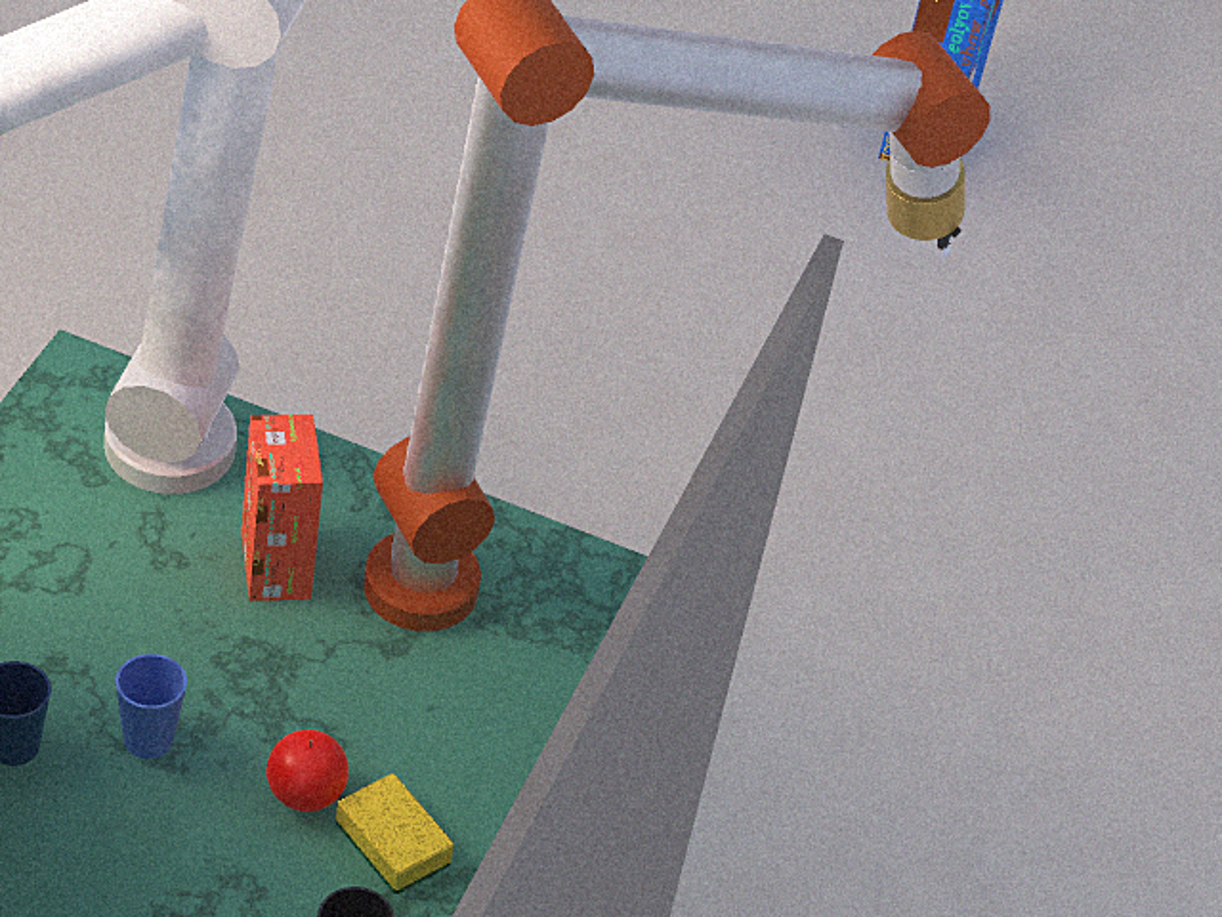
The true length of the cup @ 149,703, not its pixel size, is 0.1 m.
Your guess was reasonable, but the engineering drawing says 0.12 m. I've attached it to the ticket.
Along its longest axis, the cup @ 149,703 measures 0.12 m.
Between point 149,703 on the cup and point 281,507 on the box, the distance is 0.28 m.
